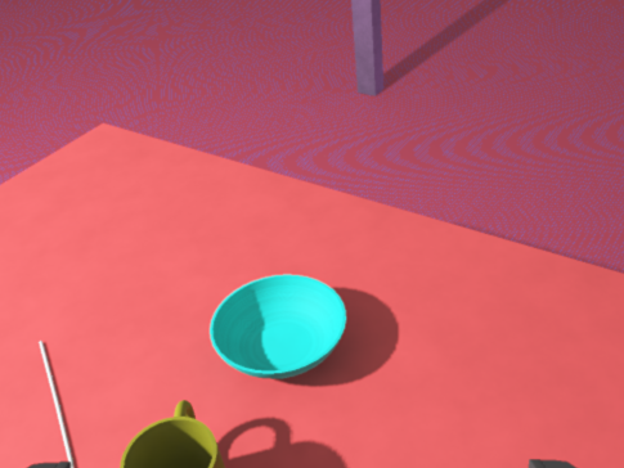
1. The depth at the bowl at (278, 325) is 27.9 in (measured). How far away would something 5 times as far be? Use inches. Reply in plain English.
That would be 139.5 in.
